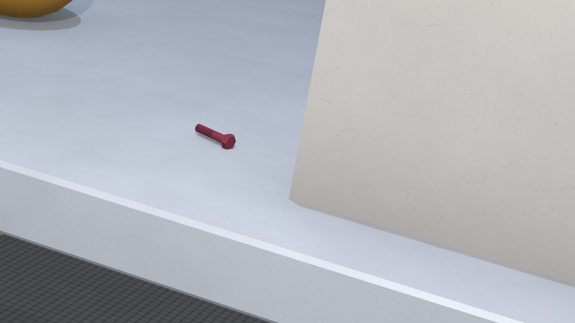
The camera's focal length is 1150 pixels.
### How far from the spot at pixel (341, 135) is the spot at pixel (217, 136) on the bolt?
It comes to 8.2 centimeters.

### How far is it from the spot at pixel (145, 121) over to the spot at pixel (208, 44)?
It comes to 17.4 centimeters.

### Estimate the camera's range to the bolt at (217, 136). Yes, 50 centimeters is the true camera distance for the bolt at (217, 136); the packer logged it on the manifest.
That's 50 centimeters.

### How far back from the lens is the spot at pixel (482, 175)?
42.2 centimeters.

